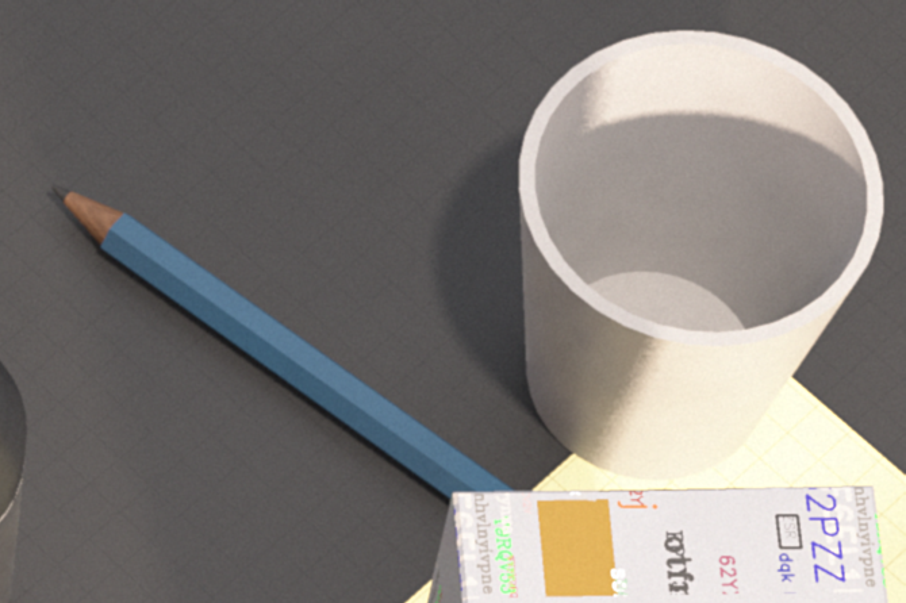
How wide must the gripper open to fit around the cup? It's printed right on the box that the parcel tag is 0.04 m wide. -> 0.07 m.
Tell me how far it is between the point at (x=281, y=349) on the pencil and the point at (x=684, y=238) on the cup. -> 0.09 m.
